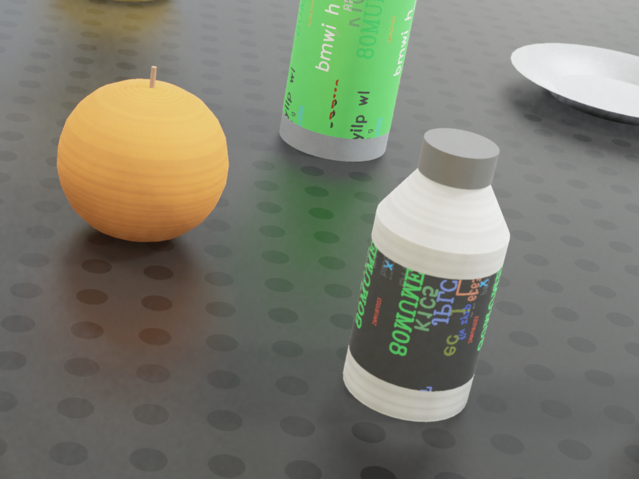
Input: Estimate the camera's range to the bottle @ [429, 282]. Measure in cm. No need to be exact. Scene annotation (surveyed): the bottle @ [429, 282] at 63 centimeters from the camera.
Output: 63
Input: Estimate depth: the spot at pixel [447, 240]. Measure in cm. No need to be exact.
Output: 62
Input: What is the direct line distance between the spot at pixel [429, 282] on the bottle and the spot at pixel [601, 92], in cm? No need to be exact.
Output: 69
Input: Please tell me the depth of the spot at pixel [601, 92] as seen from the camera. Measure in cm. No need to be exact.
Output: 126
